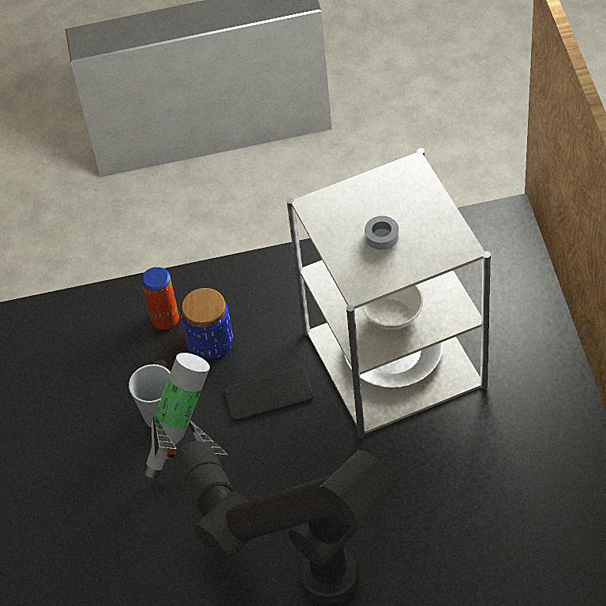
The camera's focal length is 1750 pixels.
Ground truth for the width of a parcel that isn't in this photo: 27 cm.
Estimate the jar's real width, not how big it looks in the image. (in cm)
8 cm
